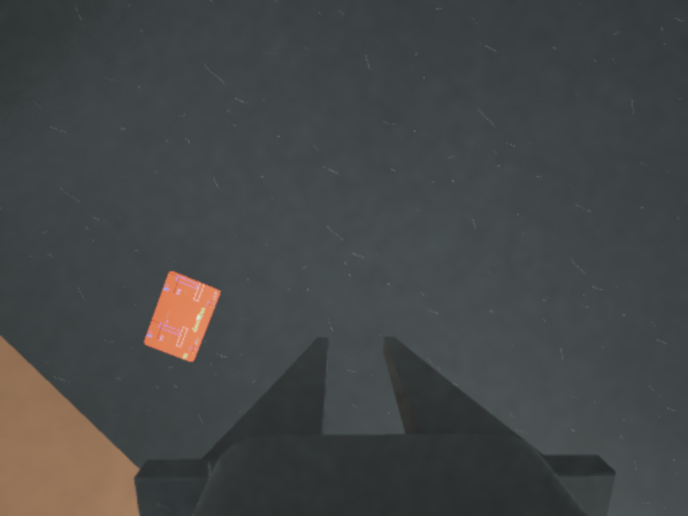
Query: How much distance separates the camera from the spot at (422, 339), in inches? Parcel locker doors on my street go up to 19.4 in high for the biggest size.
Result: 12.7
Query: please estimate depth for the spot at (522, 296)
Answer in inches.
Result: 12.5
